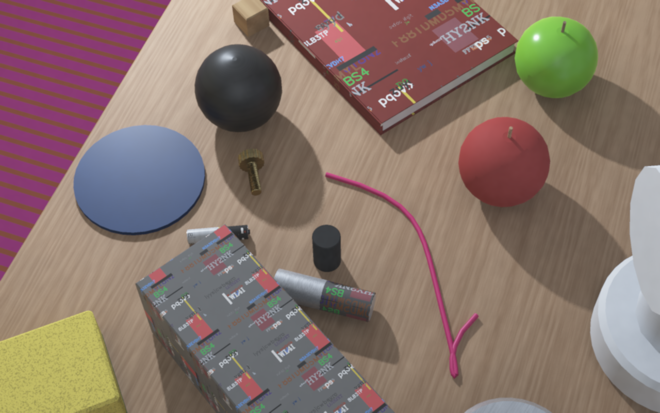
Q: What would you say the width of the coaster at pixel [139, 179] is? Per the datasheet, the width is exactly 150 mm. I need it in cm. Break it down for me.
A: True size ≈ 15.0 cm, as given
No estimate is needed, so the answer is 15.0 cm.
